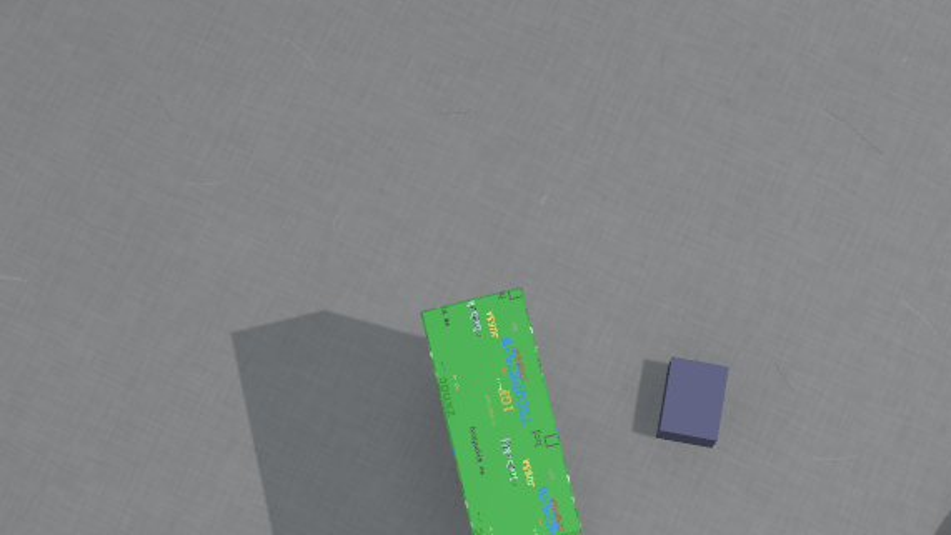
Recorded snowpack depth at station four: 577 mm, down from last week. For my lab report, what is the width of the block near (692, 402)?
26 mm
